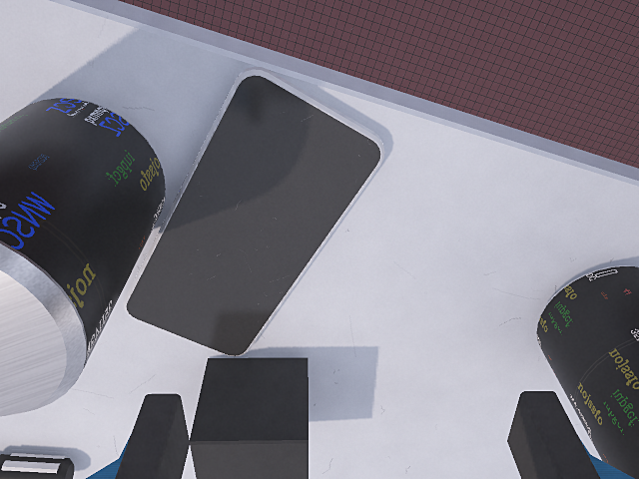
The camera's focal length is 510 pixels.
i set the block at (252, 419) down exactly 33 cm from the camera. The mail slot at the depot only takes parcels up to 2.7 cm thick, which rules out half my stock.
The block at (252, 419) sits 33 cm from the camera.
